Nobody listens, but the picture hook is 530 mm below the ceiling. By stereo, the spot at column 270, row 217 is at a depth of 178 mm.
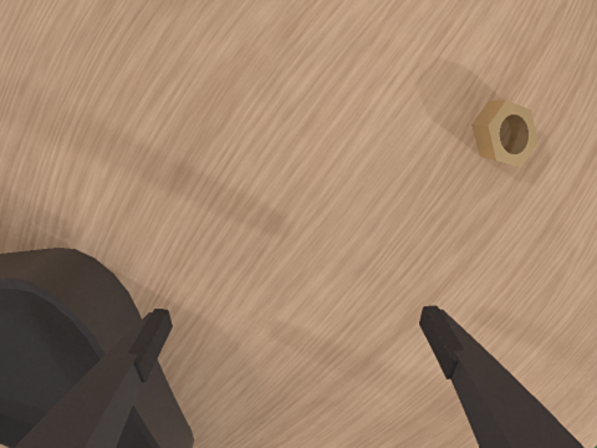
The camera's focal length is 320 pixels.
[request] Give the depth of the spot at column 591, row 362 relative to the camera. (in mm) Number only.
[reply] 242
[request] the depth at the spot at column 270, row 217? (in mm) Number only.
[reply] 178
